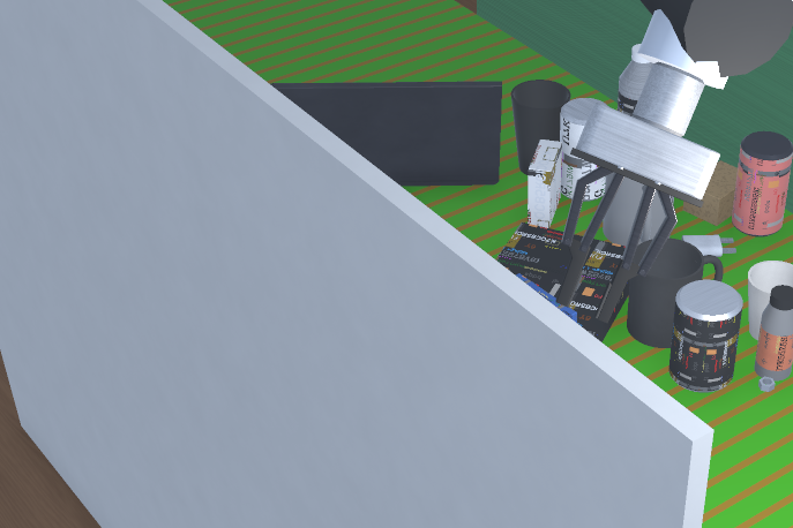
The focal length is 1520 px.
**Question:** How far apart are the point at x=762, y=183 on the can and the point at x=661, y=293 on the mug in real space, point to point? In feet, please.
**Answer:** 0.9 ft.

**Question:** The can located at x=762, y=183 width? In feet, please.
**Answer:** 0.2 ft.

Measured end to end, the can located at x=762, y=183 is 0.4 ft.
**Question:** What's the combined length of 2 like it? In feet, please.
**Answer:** 0.8 ft.

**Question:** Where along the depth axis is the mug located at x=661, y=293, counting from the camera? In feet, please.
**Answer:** 5.2 ft.

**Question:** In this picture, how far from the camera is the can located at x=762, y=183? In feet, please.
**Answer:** 5.7 ft.

